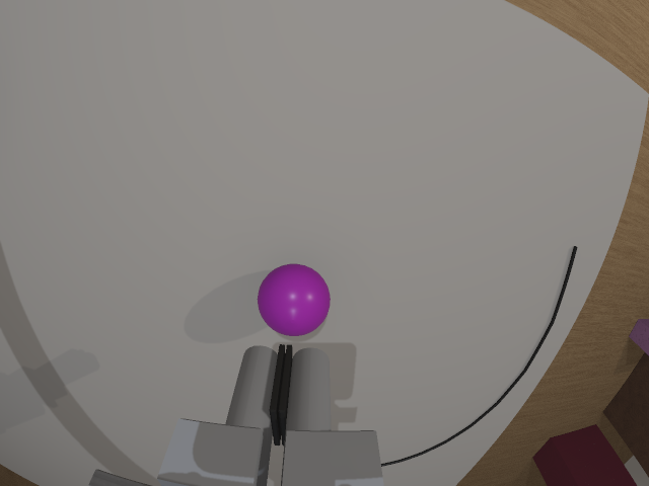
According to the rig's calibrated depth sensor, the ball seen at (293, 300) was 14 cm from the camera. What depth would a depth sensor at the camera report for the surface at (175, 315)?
about 17.9 cm
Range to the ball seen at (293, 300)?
14 cm
